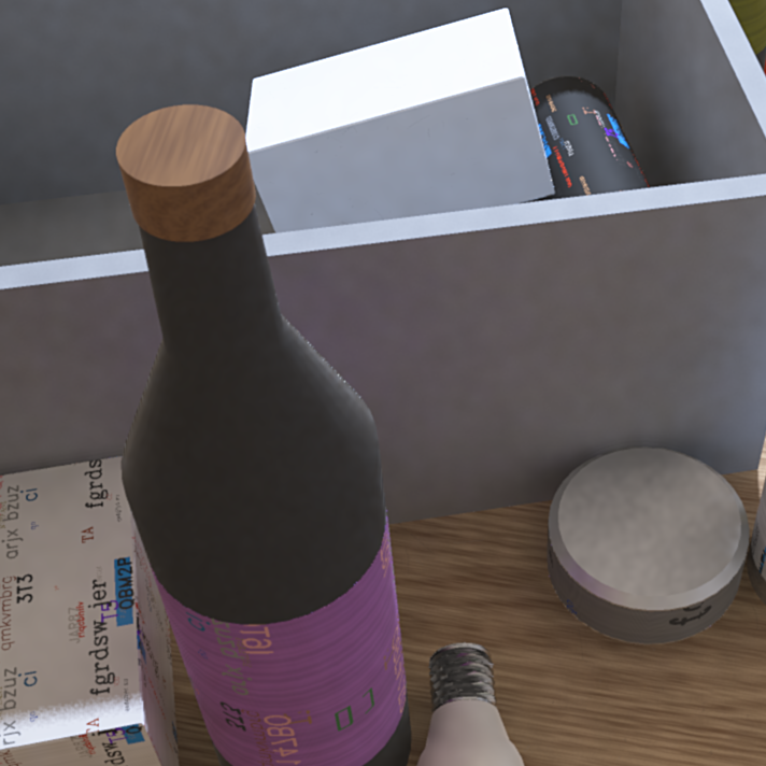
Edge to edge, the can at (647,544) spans 8.3 centimetres.
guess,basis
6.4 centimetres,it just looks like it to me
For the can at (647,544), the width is 8.3 centimetres.
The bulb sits 51 centimetres from the camera.
